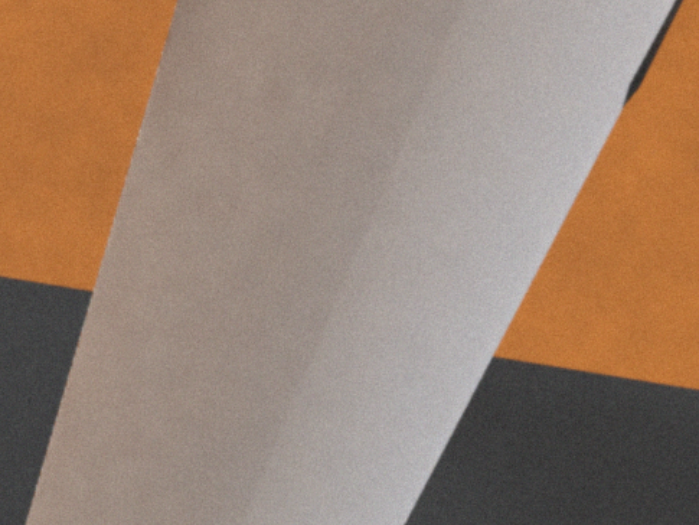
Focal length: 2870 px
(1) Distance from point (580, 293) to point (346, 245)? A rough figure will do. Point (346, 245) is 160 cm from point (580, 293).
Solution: 160 cm
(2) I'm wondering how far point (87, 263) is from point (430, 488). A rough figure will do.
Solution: about 109 cm
